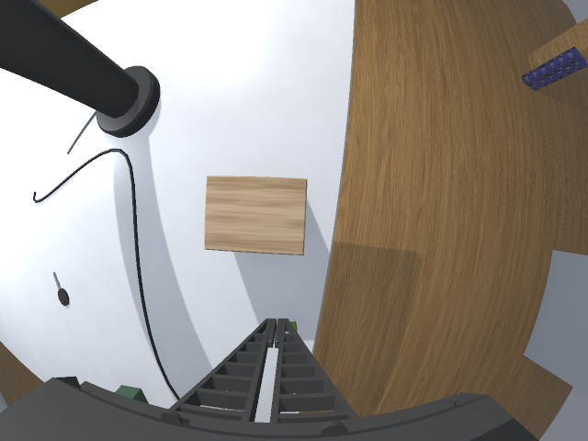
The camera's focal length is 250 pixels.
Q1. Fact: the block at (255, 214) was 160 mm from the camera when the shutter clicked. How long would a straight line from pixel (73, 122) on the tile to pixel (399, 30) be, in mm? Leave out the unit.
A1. 1535

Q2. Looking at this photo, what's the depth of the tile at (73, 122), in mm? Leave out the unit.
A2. 220

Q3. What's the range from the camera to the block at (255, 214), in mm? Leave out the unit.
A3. 160

